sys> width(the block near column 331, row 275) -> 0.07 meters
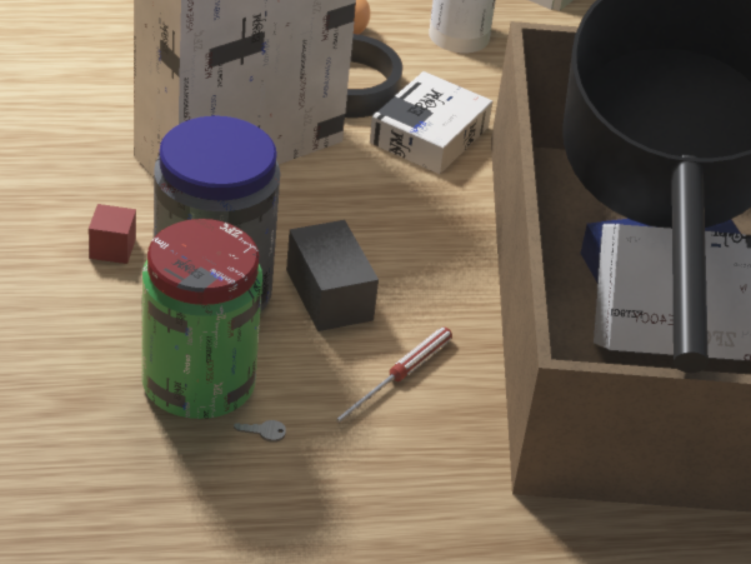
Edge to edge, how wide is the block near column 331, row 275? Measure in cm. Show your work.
Physical size = 7.0 cm (given)
There's nothing to calculate: the width is 7.0 cm.
